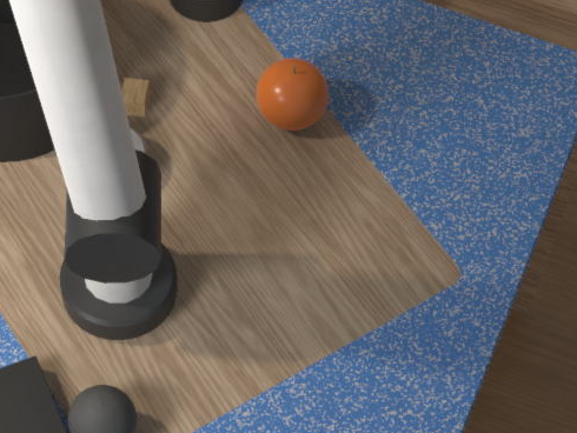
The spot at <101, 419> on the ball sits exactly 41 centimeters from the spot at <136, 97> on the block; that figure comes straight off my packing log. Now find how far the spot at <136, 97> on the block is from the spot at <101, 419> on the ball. Taking depth into account, the spot at <101, 419> on the ball and the spot at <136, 97> on the block are 41 centimeters apart.
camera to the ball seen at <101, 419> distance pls Measured from the camera, the ball seen at <101, 419> is 147 centimeters away.
